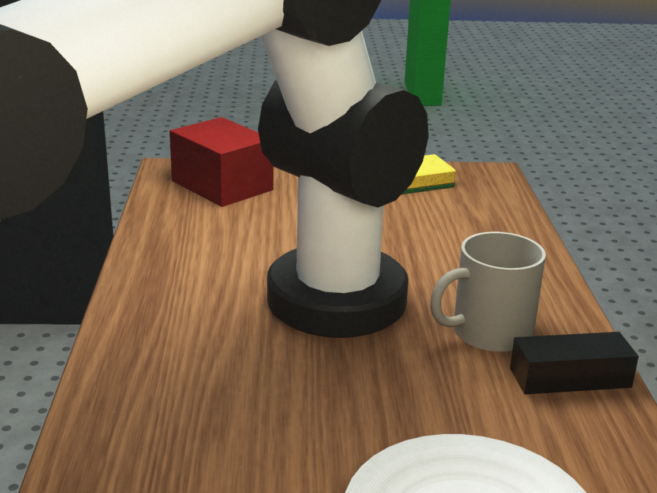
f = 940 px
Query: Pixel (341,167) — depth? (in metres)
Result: 0.827 m.
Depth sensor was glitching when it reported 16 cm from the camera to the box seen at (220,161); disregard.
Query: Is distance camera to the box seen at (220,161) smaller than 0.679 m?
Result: Nope.
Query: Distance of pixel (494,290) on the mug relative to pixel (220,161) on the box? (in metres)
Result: 0.421 m.
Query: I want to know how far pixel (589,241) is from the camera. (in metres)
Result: 2.81 m.
